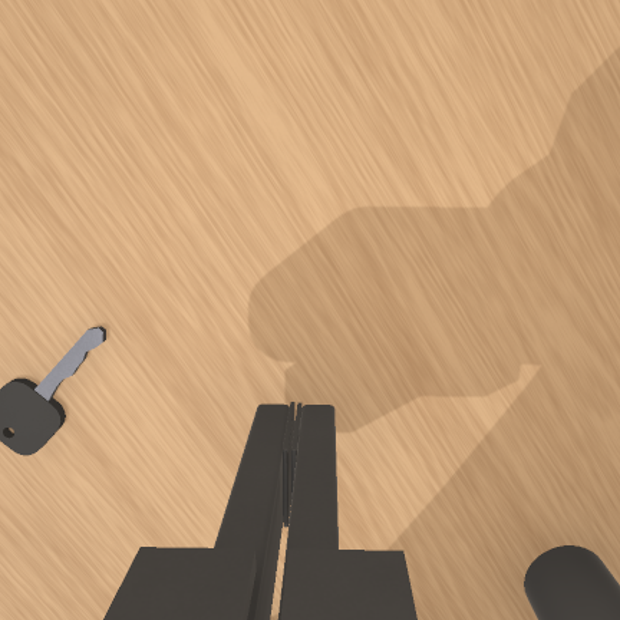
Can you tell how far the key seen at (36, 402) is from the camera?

175 mm

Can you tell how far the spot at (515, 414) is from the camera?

175 mm

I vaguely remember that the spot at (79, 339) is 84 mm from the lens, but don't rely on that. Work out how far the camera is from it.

170 mm

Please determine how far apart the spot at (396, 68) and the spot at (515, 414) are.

120 mm

